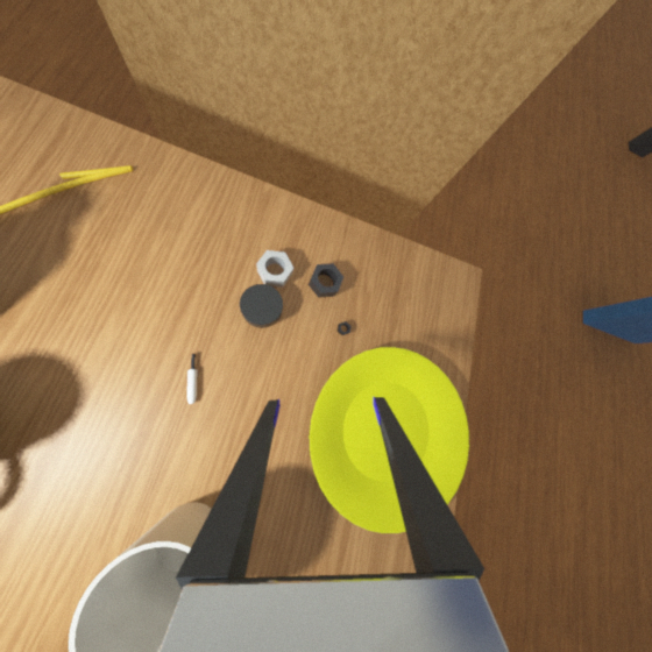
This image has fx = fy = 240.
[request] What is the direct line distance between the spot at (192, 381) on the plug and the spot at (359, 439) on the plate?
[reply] 20.3 centimeters
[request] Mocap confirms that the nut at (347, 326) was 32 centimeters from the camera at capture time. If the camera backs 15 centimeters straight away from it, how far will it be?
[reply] 47 centimeters
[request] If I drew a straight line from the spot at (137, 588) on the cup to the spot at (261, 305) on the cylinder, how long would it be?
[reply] 27.1 centimeters
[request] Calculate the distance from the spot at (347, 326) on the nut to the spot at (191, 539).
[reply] 24.9 centimeters
